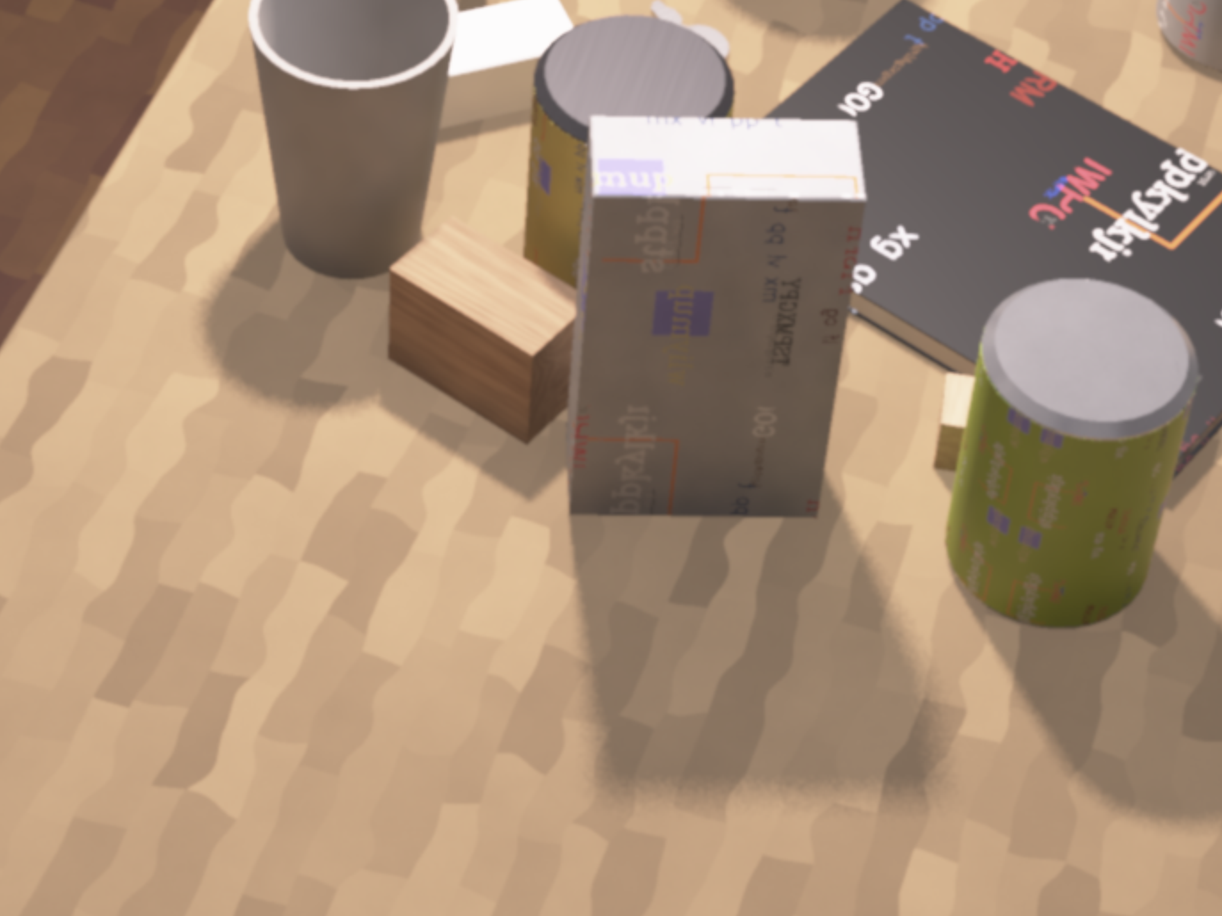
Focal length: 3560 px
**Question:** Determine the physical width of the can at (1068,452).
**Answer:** Around 72 mm across.

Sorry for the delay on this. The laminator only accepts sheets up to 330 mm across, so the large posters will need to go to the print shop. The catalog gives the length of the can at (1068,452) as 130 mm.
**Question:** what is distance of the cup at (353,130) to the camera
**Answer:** 1344 mm from the camera.

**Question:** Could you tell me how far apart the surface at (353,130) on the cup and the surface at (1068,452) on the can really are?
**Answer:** 299 mm

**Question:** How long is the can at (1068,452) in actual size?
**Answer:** 130 mm end to end.

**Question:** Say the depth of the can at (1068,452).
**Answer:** 1233 mm.

